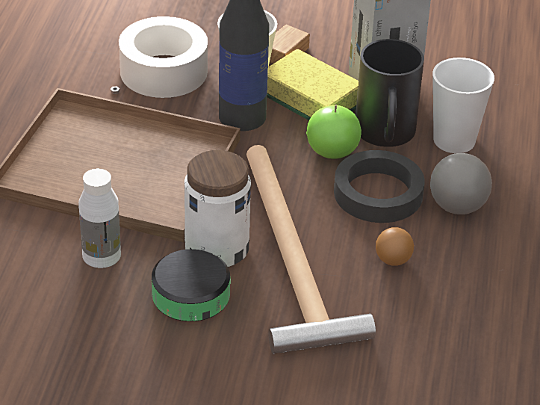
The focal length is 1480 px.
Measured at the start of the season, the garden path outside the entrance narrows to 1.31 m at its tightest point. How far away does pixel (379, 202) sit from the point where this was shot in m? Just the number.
1.72
